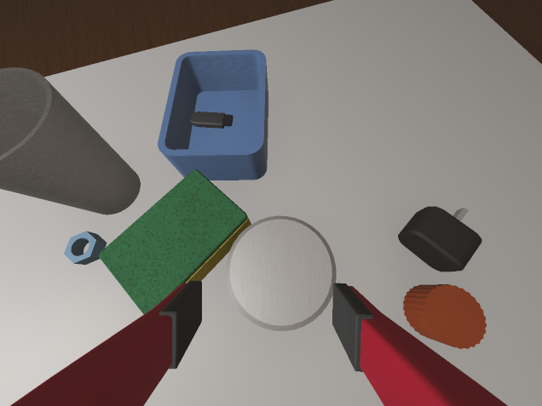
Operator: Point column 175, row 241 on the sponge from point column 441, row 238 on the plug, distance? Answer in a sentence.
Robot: Measured in 3D, the distance from point column 175, row 241 on the sponge to point column 441, row 238 on the plug is 0.206 m.
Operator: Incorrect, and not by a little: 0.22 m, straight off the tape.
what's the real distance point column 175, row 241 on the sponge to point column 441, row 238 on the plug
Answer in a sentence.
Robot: A straight line from point column 175, row 241 on the sponge to point column 441, row 238 on the plug would be 0.22 m long.
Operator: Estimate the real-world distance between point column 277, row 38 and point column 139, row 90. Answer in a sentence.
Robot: Between point column 277, row 38 and point column 139, row 90, the distance is 0.211 m.
